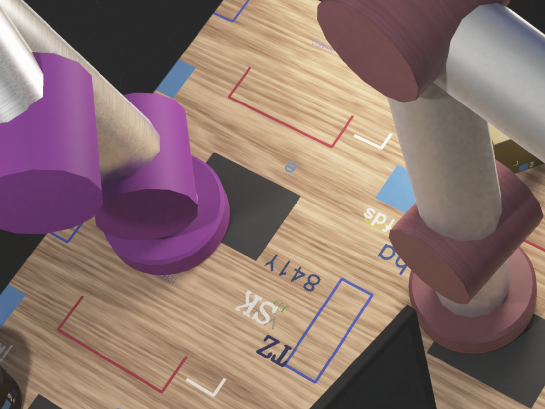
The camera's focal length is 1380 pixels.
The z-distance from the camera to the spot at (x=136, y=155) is 139 centimeters.
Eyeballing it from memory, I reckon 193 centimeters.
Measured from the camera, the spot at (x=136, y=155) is 139 centimeters away.
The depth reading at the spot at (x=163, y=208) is 143 centimeters.
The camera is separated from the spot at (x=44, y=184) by 114 centimeters.
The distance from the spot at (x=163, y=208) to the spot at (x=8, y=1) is 32 centimeters.
